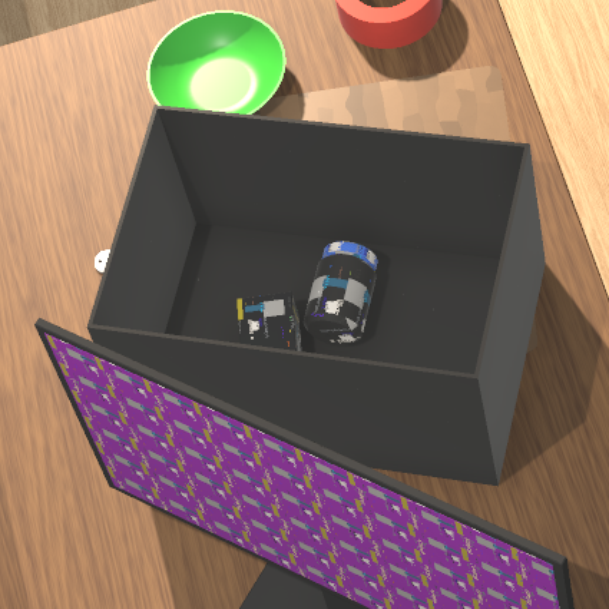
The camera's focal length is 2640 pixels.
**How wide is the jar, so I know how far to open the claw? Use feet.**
0.2 feet

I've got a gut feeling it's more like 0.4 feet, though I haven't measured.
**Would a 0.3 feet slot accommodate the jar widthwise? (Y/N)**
Y

